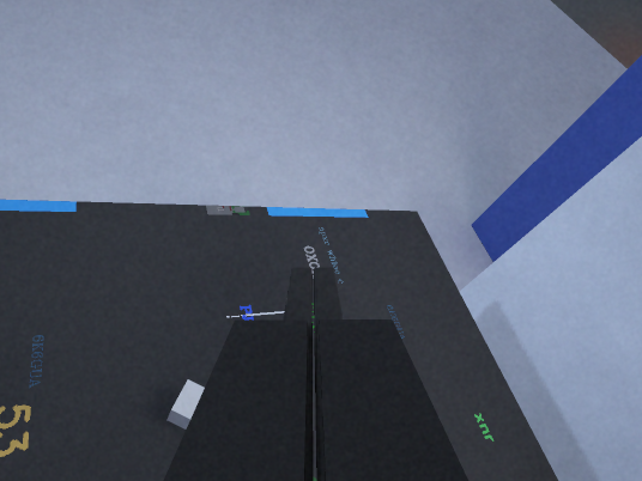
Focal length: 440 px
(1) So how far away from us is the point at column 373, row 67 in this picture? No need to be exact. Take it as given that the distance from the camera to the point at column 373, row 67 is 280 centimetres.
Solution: 280 centimetres.
